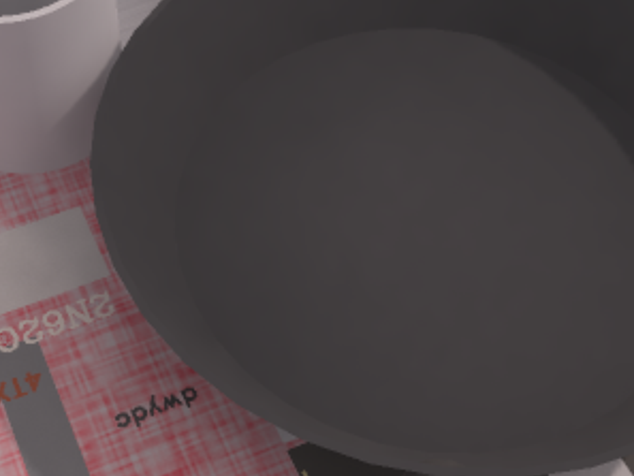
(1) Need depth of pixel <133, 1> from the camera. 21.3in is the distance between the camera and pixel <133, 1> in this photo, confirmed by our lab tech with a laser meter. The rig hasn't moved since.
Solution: 21.3in from the camera.
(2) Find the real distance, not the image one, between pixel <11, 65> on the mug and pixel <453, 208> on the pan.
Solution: 6.6in
